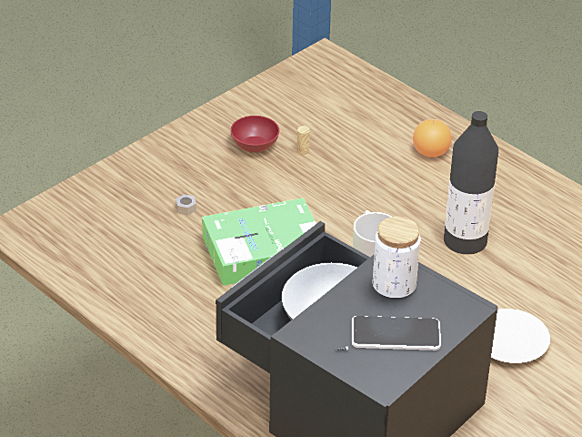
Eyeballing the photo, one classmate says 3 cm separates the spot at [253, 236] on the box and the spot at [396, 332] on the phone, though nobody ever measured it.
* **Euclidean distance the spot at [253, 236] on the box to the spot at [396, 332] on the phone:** 56 cm
